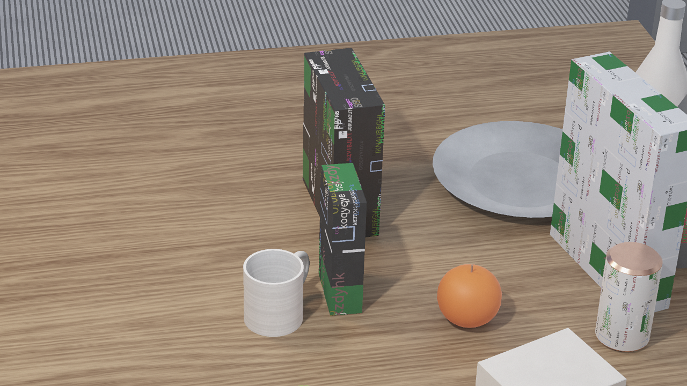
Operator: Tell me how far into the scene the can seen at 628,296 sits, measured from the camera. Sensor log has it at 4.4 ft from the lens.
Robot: 4.4 ft
